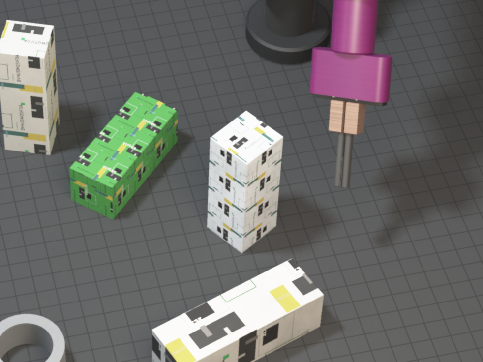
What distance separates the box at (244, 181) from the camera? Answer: 2.49 m
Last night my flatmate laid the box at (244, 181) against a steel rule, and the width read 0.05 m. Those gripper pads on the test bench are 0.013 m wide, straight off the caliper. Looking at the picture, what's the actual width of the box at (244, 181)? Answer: 0.05 m
